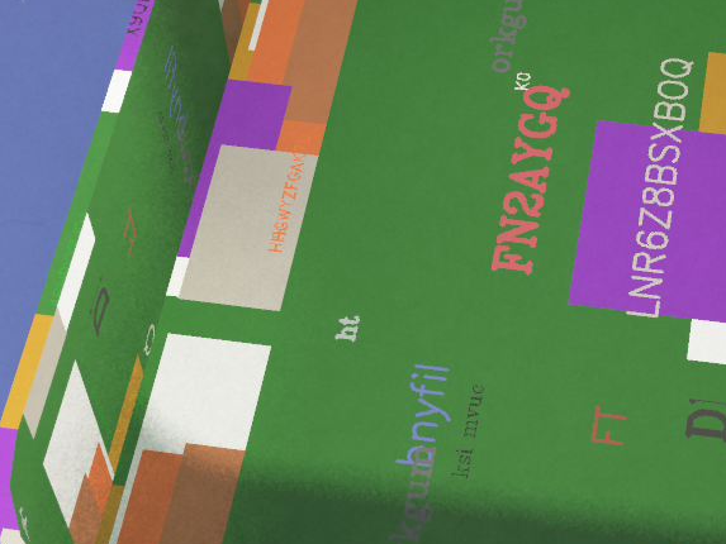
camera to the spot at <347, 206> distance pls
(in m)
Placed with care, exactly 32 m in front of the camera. I think there's been a mix-up: it looks like 0.376 m, not 32 m.
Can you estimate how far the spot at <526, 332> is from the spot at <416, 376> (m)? Approximately 0.02 m.
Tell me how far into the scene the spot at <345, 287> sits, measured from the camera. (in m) Estimated at 0.366 m.
